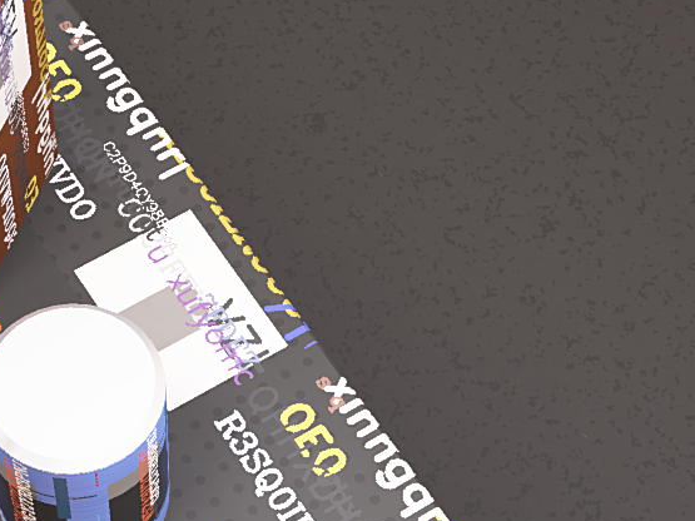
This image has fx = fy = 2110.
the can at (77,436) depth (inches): 31.8
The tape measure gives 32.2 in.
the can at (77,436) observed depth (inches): 32.2
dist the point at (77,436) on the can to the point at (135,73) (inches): 49.8
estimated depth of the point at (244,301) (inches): 38.6
